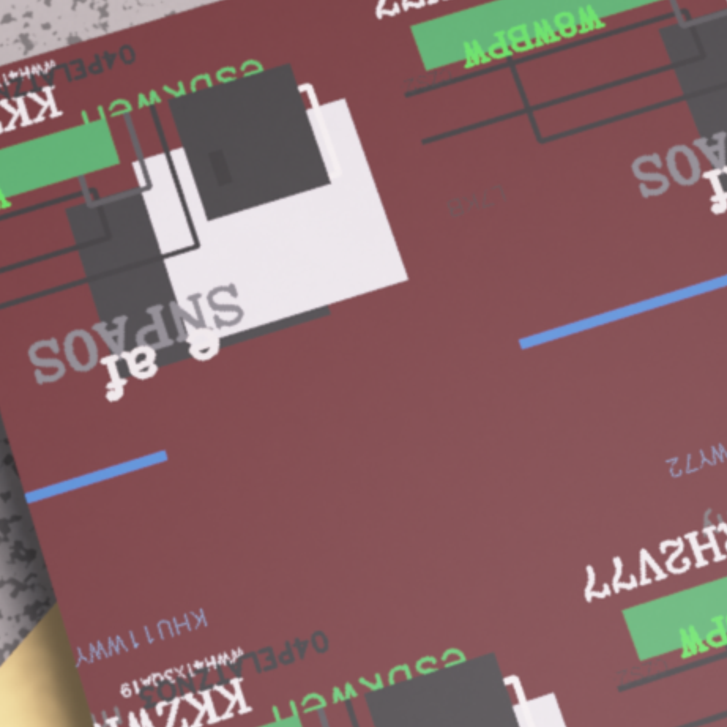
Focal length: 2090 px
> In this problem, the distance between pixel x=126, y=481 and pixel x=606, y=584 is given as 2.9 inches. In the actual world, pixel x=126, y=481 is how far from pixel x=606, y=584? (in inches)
2.9
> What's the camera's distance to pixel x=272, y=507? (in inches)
12.4
